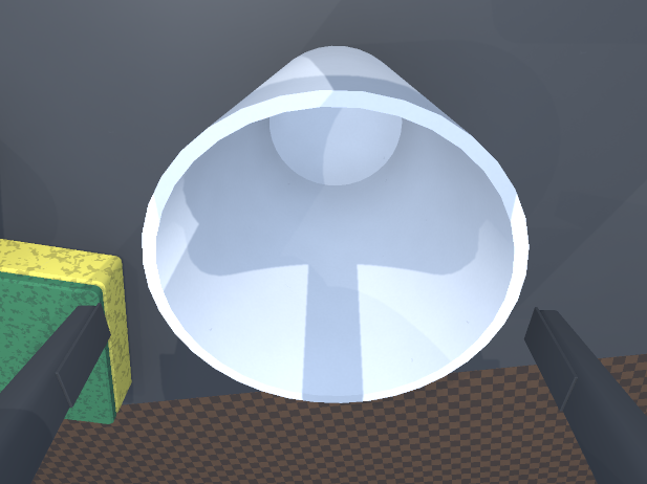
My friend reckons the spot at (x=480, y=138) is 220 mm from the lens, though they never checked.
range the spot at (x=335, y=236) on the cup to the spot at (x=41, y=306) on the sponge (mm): 141
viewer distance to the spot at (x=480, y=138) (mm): 198
